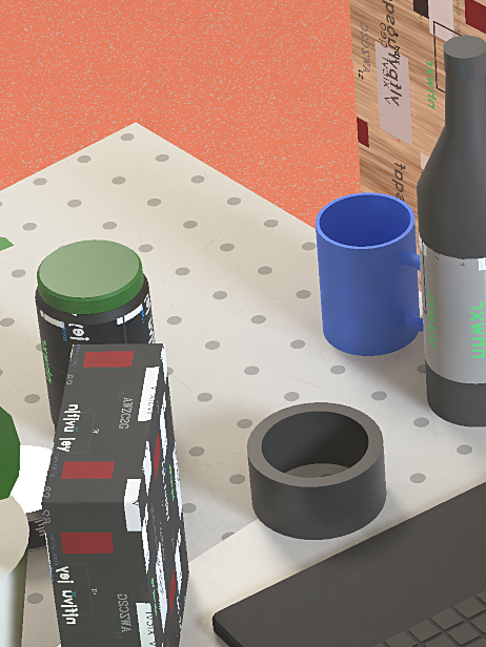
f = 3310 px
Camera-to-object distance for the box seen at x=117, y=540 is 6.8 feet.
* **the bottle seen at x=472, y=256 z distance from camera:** 7.6 feet.
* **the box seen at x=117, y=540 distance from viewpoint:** 6.8 feet.
